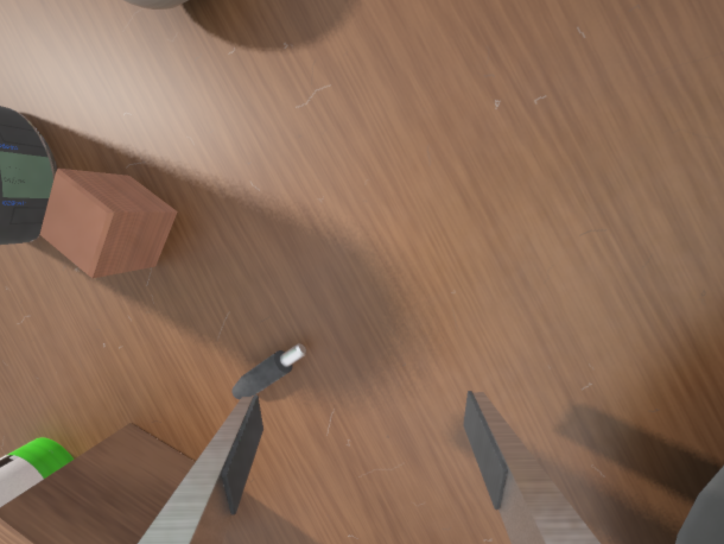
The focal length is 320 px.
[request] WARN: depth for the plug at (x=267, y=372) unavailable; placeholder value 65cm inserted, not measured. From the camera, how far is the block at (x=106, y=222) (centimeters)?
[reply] 11.3
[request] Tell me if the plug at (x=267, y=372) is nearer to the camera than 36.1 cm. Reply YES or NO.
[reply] YES
